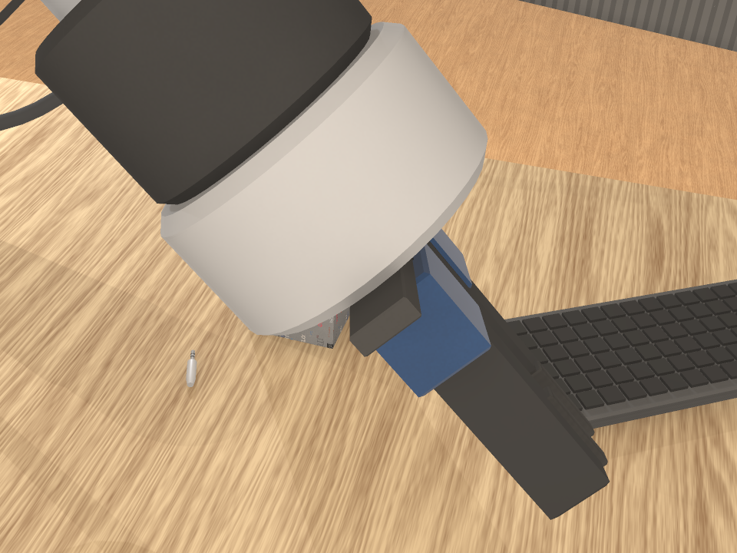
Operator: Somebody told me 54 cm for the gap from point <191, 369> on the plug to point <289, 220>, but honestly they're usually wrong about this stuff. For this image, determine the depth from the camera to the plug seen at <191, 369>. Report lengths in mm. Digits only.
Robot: 750
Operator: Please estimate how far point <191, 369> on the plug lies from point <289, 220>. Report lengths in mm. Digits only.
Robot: 564
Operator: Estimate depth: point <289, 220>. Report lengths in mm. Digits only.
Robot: 206
